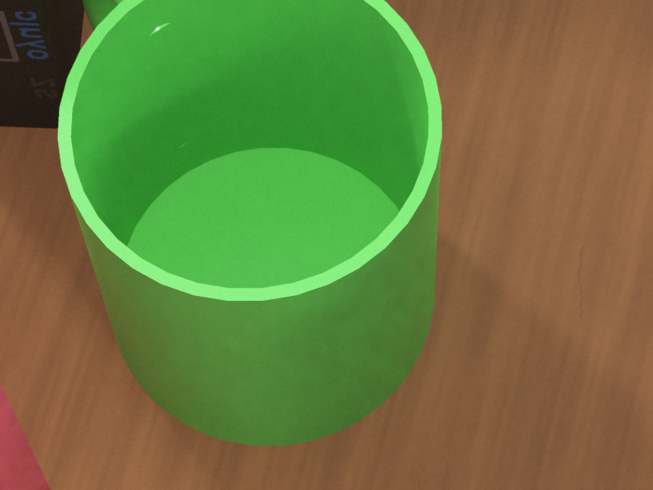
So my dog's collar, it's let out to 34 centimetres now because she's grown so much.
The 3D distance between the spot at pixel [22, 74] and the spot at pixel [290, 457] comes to 12 centimetres.
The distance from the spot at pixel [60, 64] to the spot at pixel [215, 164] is 5 centimetres.
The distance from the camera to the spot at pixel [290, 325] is 52 centimetres.
